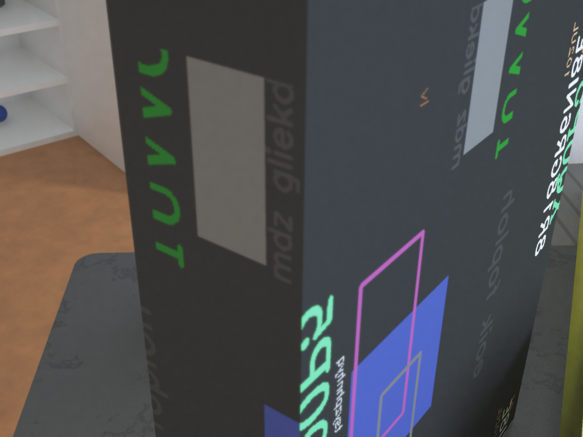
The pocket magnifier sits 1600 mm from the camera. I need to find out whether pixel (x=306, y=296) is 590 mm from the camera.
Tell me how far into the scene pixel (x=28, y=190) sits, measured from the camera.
1890 mm
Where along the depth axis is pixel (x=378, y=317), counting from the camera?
210 mm
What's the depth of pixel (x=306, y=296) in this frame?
172 mm
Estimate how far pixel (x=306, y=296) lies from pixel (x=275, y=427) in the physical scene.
45 mm
